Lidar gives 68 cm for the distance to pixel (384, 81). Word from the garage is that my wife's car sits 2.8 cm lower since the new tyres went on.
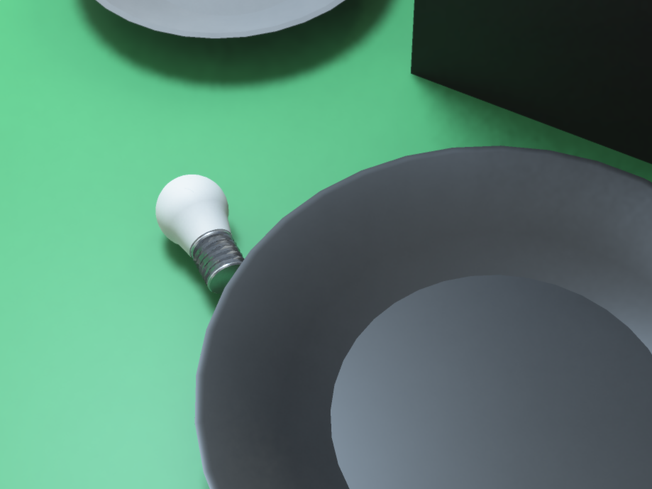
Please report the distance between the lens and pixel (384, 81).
68 cm
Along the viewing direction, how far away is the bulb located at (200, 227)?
59.1 cm
